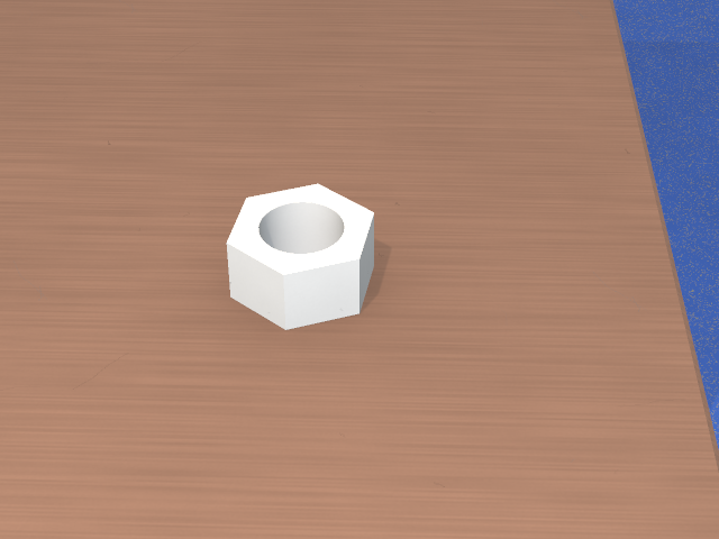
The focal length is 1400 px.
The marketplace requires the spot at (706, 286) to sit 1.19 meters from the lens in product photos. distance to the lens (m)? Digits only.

1.66

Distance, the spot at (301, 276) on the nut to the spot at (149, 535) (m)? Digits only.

0.09

